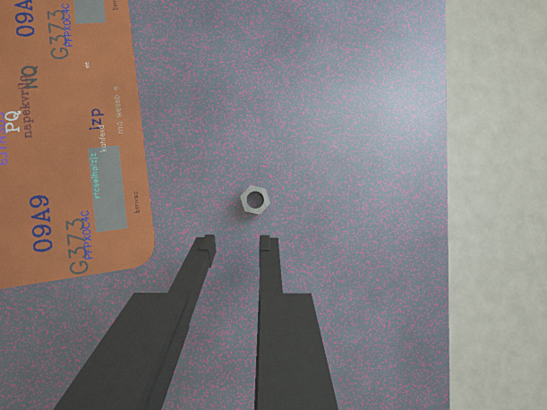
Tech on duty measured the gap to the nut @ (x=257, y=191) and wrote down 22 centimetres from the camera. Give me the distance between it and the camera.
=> 22 centimetres.
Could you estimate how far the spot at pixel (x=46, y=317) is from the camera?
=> 20.2 centimetres.
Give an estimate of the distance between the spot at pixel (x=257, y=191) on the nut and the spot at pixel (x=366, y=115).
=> 13.1 centimetres.
